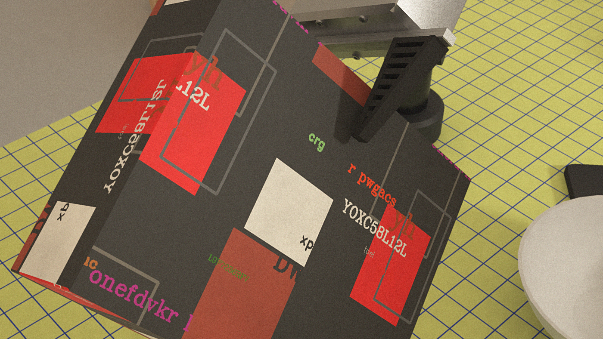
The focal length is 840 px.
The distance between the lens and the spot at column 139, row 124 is 35.5 cm.
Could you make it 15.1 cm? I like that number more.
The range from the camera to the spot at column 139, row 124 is 35.5 cm.
